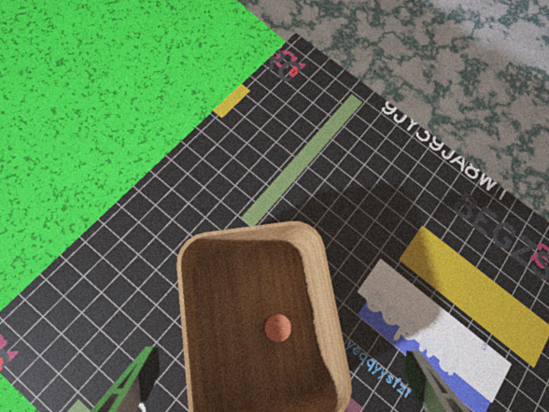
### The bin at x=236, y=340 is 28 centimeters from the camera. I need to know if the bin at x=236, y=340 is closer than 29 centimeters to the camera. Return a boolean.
true

